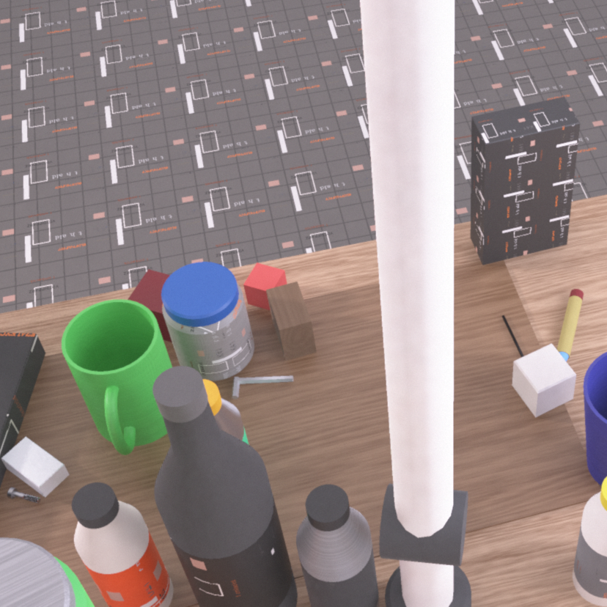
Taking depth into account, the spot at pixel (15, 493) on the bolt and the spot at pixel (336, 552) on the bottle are 33.9 centimetres apart.
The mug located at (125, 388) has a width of 7.7 centimetres.
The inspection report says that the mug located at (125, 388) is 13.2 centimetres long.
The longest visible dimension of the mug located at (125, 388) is 13.2 centimetres.
